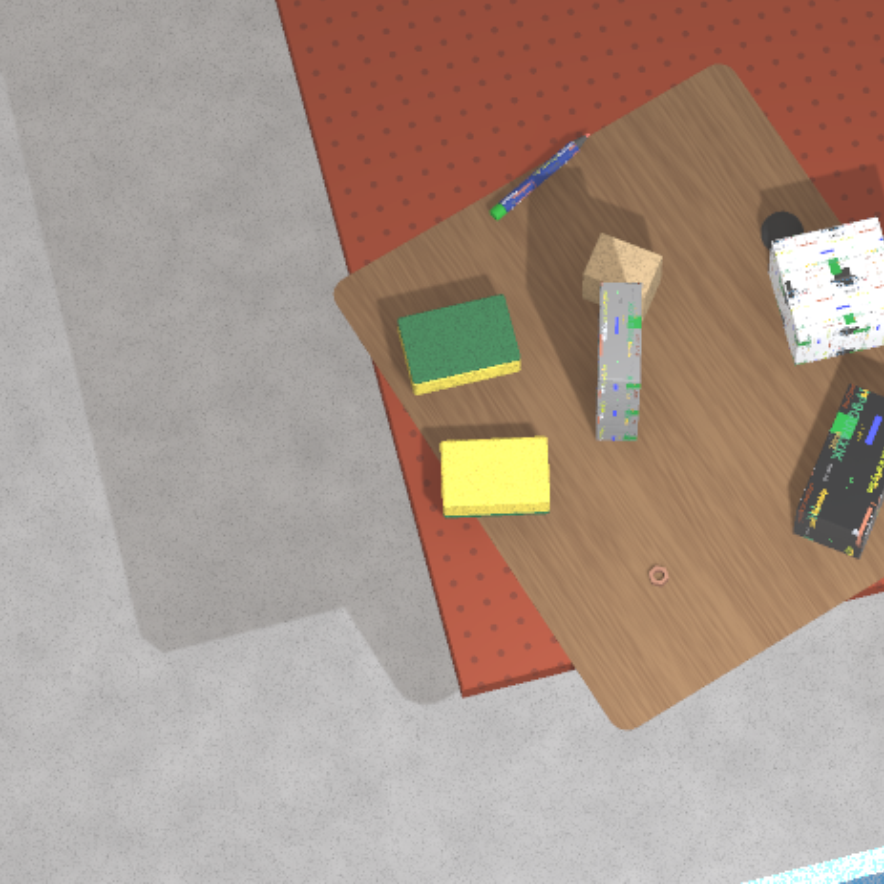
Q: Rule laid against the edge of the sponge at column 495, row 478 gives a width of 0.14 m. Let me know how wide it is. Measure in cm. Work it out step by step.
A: Actual span: about 14.0 cm (as stated)
No estimate is needed, so the answer is 14.0 cm.
